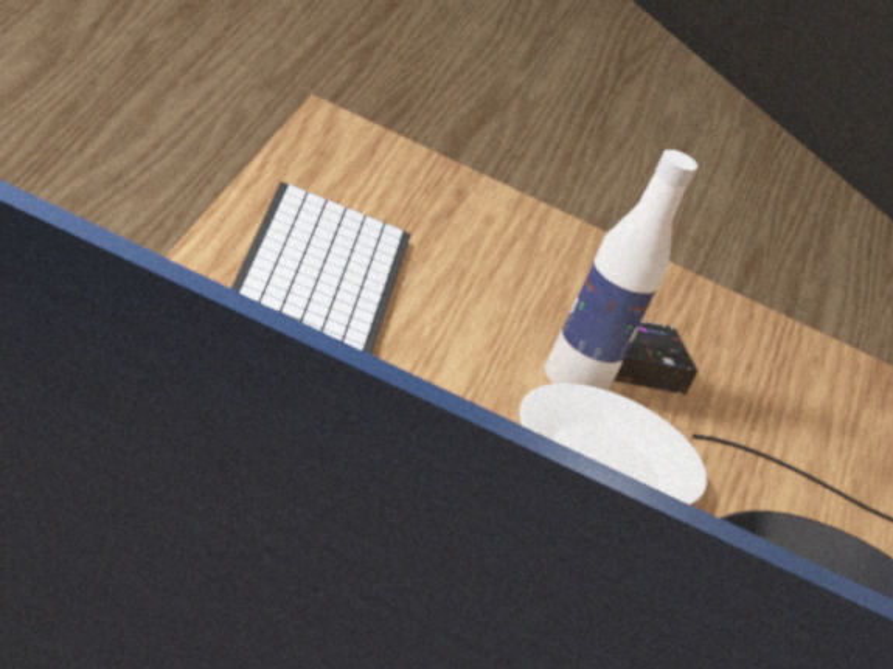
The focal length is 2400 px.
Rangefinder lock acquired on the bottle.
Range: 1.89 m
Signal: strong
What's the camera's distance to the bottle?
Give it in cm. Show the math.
Depth = 189.0 cm (your figure)
There's nothing to calculate: the depth is 189.0 cm.
